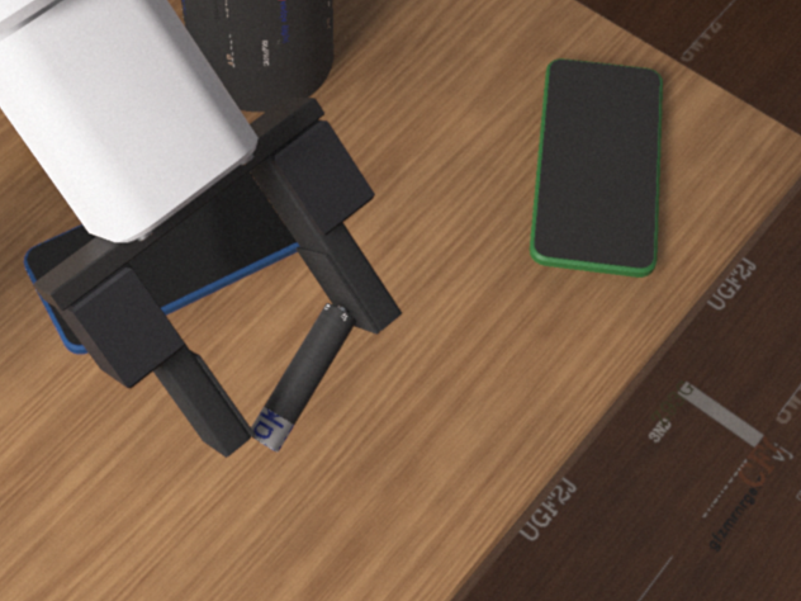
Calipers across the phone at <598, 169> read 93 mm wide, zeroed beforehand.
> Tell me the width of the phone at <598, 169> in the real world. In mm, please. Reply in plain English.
93 mm
